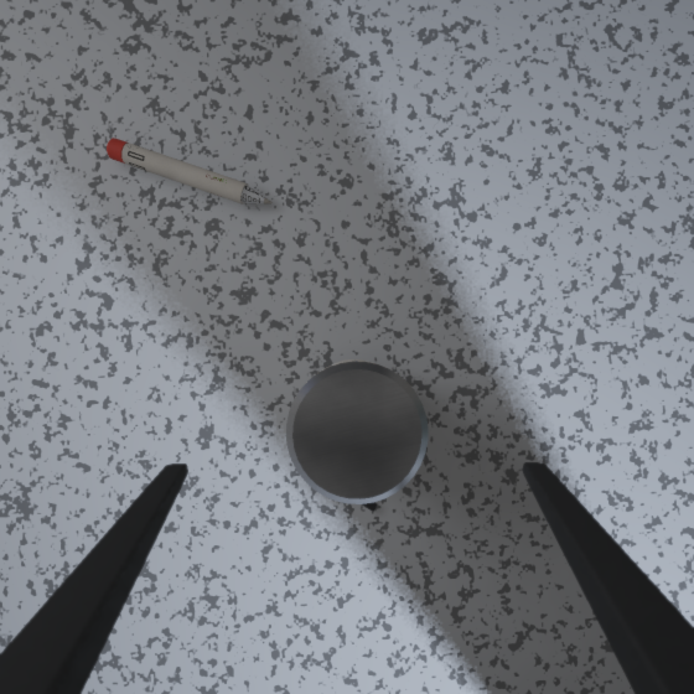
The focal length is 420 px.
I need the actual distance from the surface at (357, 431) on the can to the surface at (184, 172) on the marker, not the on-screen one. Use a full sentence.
Measured point to point, the surface at (357, 431) on the can and the surface at (184, 172) on the marker are 9.3 in apart.
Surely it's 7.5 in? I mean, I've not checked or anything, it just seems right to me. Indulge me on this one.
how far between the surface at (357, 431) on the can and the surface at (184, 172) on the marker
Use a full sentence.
The distance from the surface at (357, 431) on the can to the surface at (184, 172) on the marker is 9.3 in.
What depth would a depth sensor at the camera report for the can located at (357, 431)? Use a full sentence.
Along the camera's viewing axis, the can located at (357, 431) is 8.3 in out.
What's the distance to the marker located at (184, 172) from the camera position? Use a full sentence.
The camera sees the marker located at (184, 172) at a depth of 12.2 in.
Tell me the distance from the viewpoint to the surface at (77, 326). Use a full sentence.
Seen from the camera, the surface at (77, 326) lies at a depth of 12.8 in.
